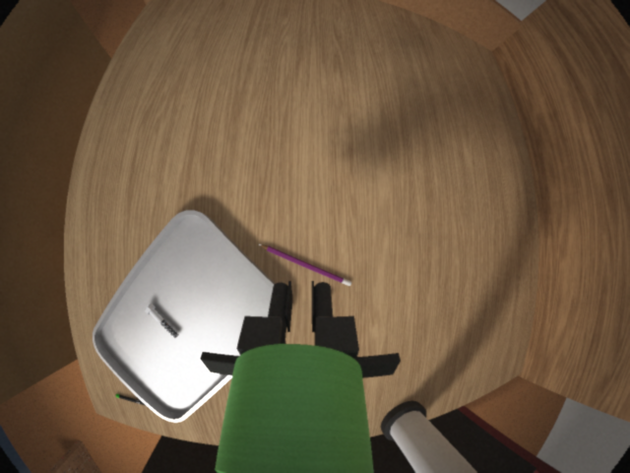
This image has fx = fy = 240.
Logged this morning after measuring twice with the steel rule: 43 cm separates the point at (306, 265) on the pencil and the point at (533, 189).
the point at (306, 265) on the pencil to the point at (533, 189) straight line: 43 cm
